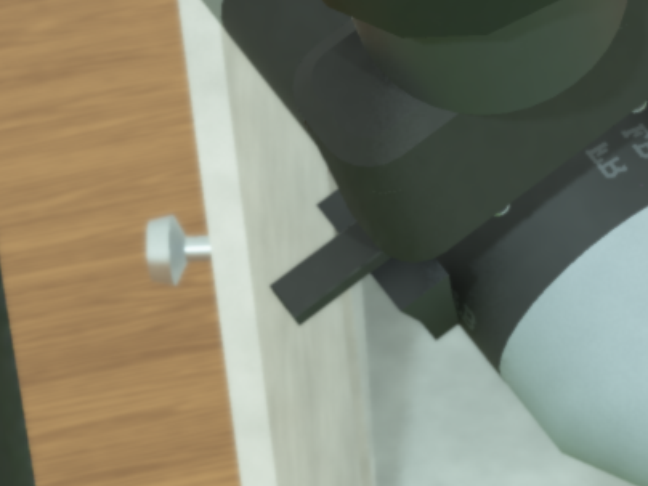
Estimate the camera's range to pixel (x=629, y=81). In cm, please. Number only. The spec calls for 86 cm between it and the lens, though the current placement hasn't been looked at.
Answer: 72.6
